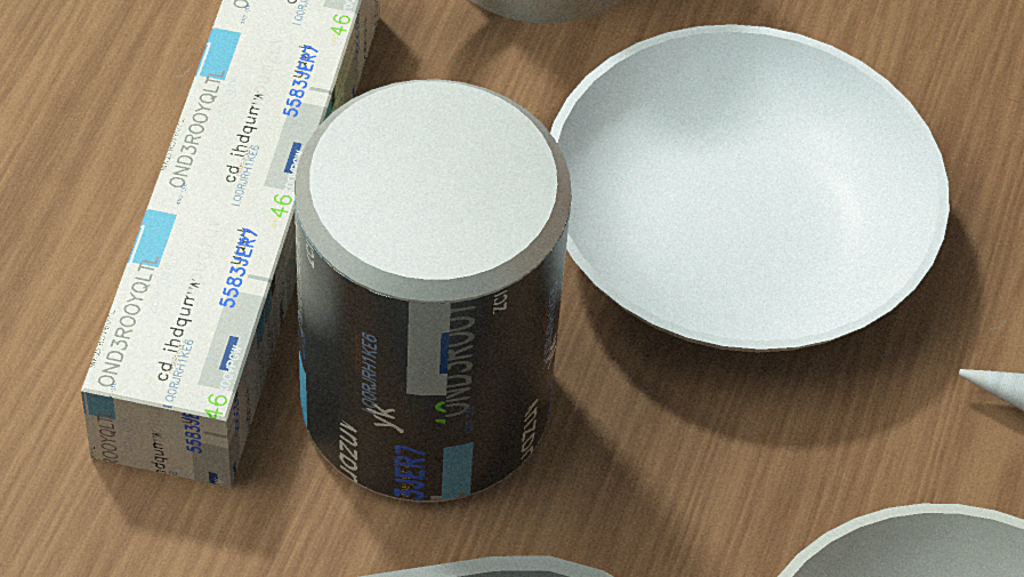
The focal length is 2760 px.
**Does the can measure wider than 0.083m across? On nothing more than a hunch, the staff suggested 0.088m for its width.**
no

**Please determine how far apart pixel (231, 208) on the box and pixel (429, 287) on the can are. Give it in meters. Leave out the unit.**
0.119

